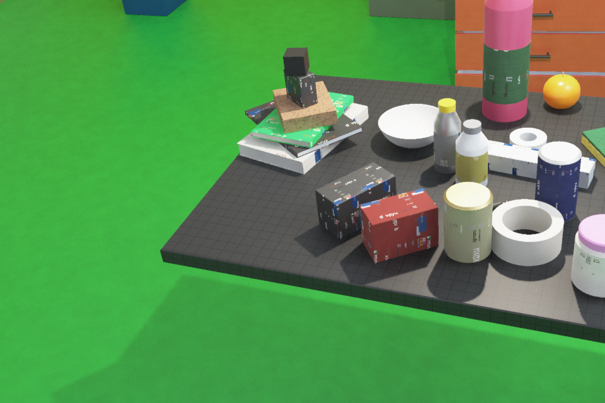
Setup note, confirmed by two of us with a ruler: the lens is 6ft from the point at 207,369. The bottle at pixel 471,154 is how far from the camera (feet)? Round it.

4

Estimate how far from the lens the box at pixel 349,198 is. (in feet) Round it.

4

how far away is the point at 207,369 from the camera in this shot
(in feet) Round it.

6

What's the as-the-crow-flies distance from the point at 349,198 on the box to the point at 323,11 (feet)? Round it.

8

